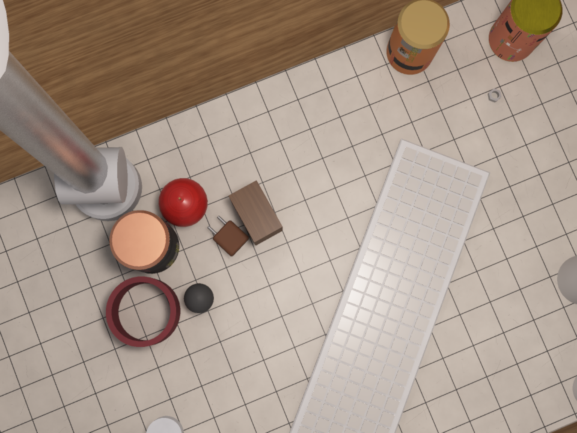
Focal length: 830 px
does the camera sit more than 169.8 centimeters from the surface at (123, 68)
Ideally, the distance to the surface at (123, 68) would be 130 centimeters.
yes

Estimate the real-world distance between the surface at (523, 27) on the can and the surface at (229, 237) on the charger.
approximately 46.5 centimeters

